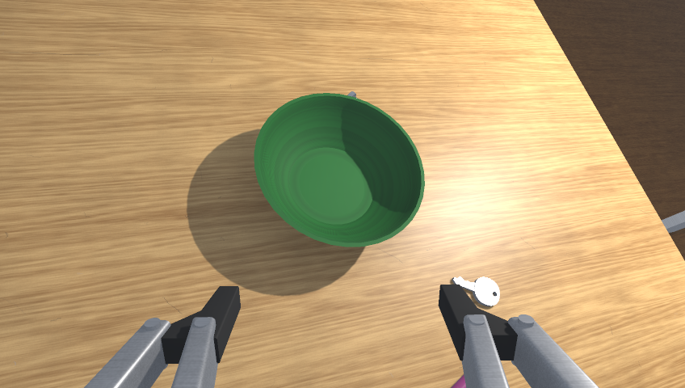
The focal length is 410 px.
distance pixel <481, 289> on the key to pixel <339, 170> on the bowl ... 0.158 metres.
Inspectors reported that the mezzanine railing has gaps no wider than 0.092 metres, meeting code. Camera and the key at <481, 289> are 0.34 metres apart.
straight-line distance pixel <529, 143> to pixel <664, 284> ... 0.187 metres.
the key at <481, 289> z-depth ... 0.34 metres.
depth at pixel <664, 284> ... 0.401 metres.
